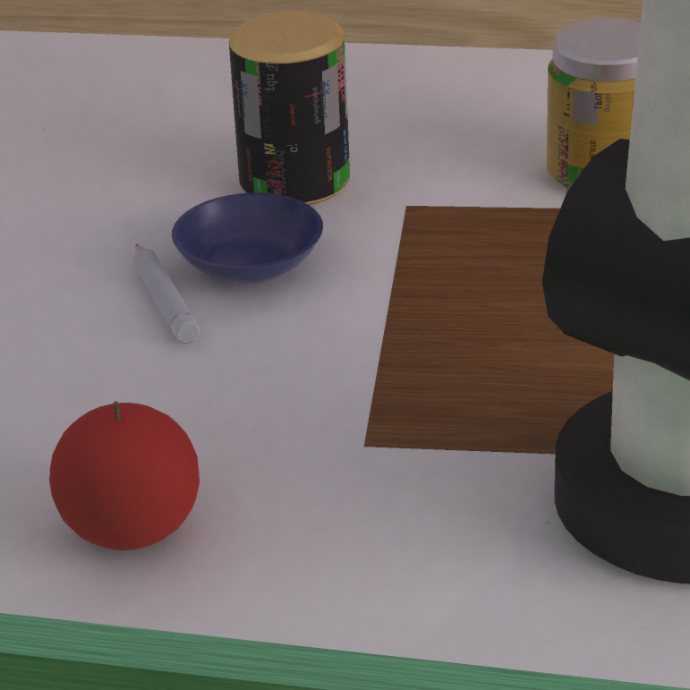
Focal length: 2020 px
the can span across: 7 cm
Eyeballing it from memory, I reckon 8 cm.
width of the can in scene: 7 cm
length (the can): 12 cm
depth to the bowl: 128 cm
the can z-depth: 128 cm
